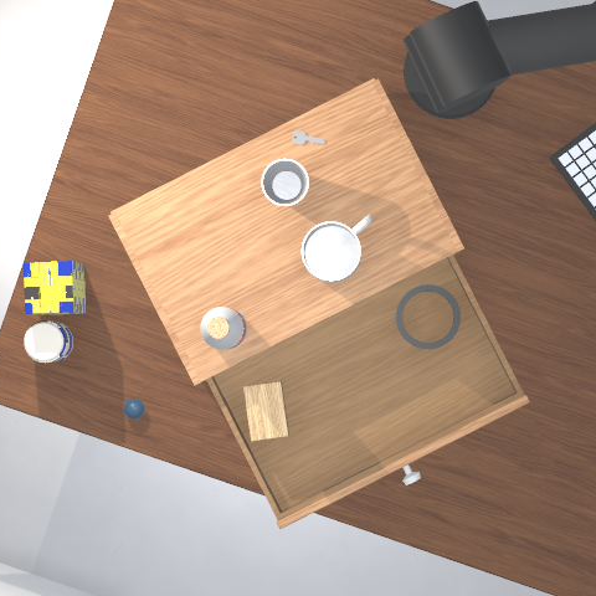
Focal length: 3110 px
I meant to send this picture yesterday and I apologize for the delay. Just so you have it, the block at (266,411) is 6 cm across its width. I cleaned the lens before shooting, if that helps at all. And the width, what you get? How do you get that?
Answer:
Real span ≈ 6.0 cm (from the question)
Answer: 6.0 cm
